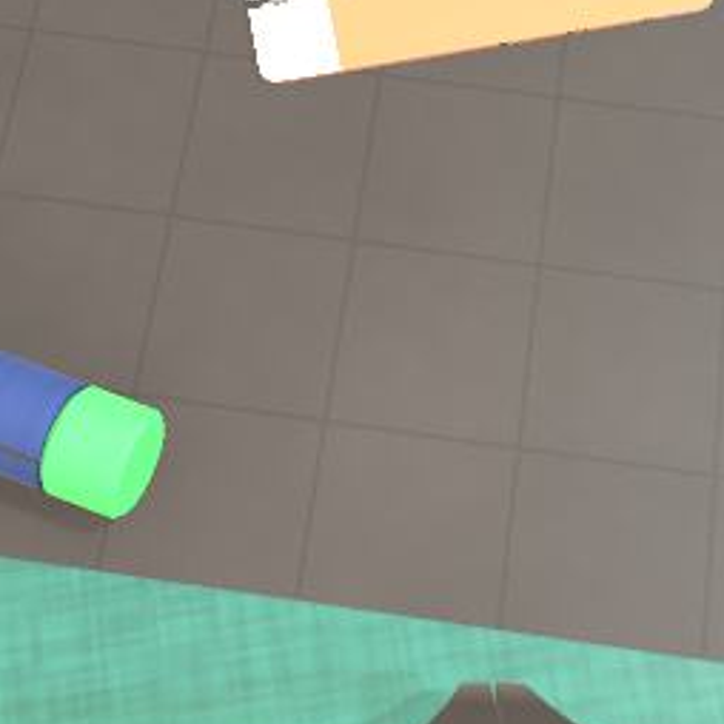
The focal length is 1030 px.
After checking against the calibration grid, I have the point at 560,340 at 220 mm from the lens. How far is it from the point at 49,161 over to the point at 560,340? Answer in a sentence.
I get 121 mm.
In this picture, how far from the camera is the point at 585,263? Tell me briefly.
224 mm.
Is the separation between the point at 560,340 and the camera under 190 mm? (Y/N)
N
